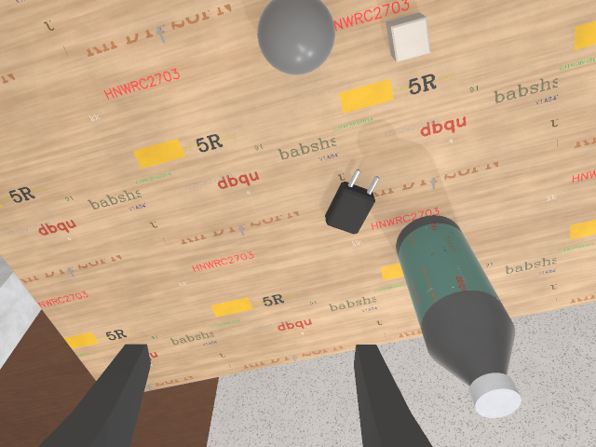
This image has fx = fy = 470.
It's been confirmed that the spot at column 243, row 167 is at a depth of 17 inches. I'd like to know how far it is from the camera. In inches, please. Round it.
That's 17 inches.

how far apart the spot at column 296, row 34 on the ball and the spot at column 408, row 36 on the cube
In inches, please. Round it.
Straight line: 4 inches.

